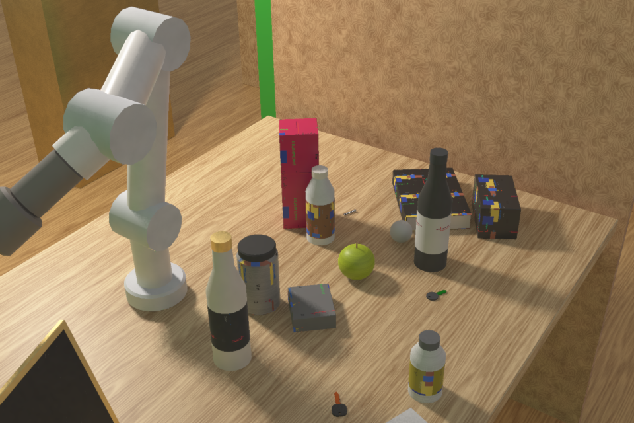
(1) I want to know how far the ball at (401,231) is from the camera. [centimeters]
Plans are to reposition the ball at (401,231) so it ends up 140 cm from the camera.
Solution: approximately 145.9 cm
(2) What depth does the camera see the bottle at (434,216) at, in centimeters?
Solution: approximately 134.1 cm
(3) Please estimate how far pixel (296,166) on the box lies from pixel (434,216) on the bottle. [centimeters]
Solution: approximately 28.2 cm
